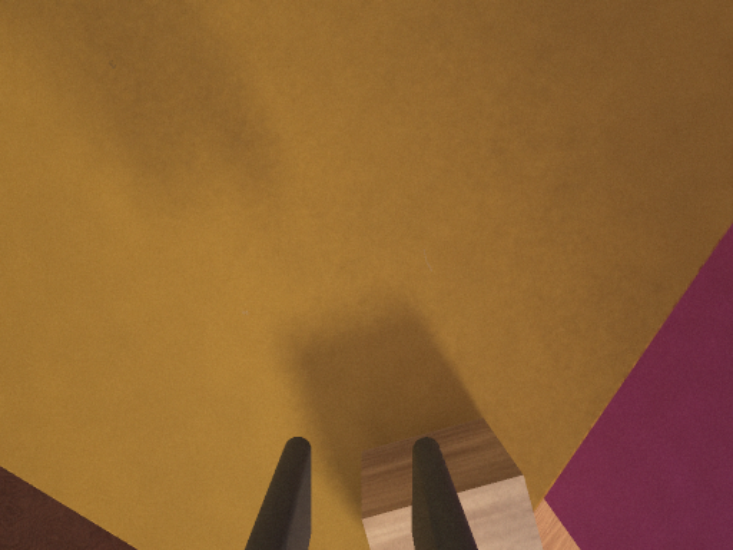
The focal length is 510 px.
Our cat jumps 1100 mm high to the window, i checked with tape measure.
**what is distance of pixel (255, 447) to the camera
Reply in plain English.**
188 mm or so.

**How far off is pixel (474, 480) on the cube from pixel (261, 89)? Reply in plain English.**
The distance is about 146 mm.

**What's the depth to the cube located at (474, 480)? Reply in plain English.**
It's roughly 146 mm from the lens.

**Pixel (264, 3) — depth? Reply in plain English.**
Depth: 178 mm.

